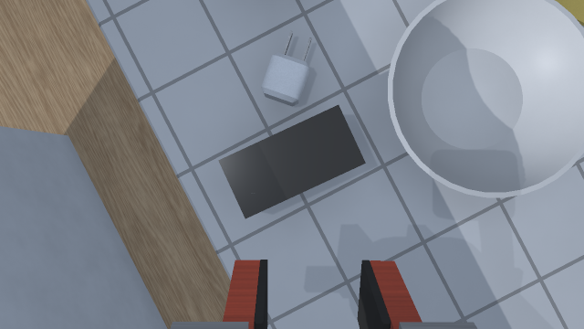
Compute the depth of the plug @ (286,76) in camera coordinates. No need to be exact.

The depth is 0.26 m.

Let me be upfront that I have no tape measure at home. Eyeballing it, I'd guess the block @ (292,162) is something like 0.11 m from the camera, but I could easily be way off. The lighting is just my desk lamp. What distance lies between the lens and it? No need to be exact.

I'd estimate 0.24 m.

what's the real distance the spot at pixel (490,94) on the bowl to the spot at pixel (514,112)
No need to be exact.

It comes to 0.02 m.

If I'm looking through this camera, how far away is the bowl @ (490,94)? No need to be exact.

0.28 m or so.

